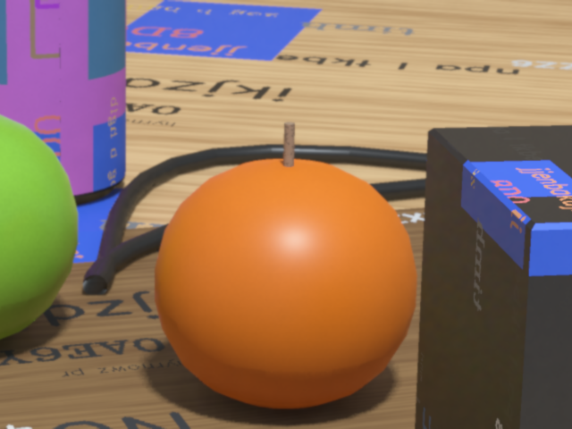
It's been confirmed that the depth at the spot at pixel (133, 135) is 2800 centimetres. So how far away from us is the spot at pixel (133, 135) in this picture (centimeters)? 2800 centimetres can't be right. It looks like about 73 centimetres.
